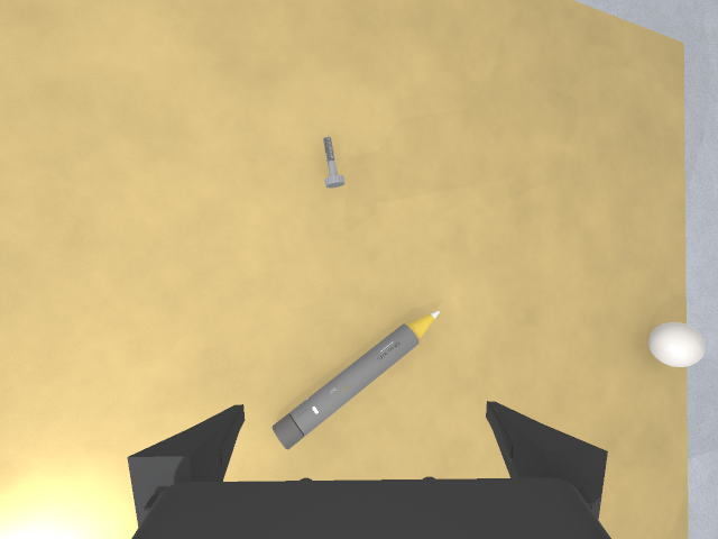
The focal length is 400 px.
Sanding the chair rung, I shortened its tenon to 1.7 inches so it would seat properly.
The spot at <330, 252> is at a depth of 12 inches.
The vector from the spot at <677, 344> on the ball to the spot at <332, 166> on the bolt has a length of 13 inches.
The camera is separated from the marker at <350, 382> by 11 inches.
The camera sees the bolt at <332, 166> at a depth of 11 inches.
